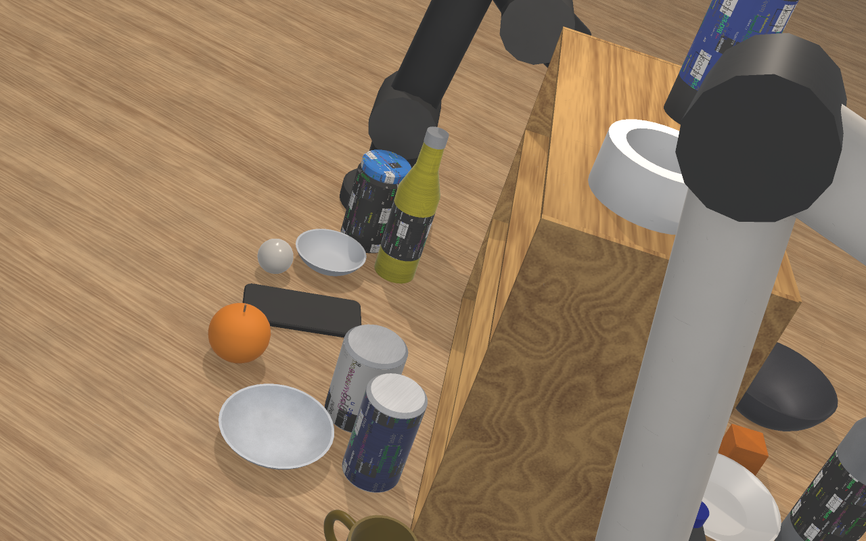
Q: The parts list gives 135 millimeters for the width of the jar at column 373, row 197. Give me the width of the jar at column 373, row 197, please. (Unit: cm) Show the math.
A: Real span = 13.5 cm (as stated)
Answer: 13.5 cm
